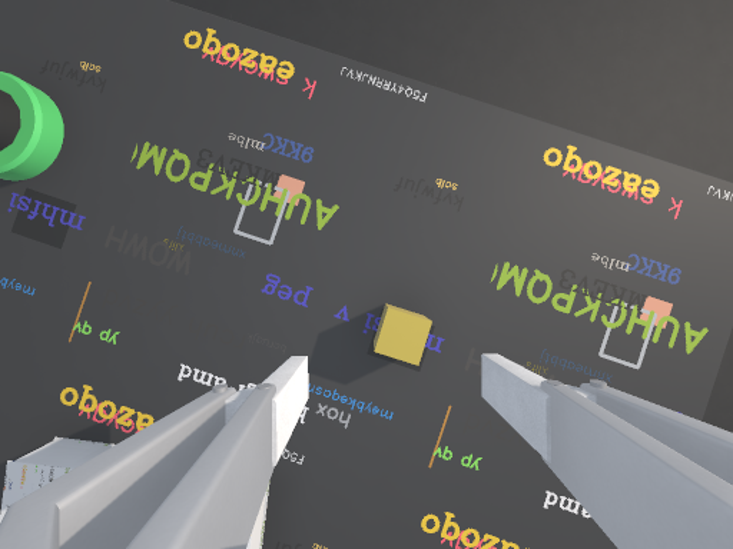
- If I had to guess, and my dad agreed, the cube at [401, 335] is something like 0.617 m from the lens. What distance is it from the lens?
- 0.218 m
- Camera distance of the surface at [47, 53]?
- 0.262 m
